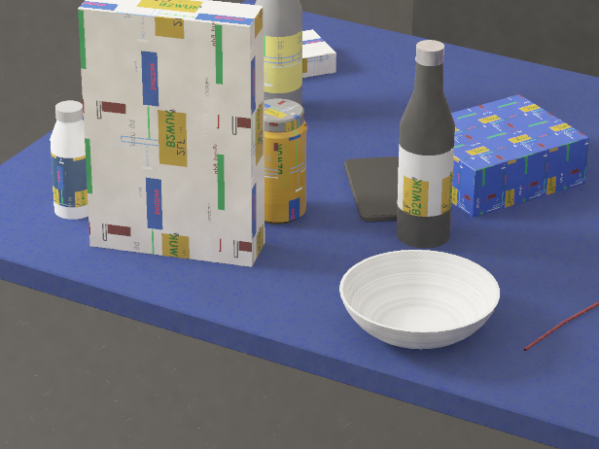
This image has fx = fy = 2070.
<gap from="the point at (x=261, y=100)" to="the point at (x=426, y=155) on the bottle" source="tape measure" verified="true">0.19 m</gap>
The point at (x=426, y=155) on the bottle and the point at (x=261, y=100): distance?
0.19 m
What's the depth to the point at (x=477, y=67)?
2.7 m
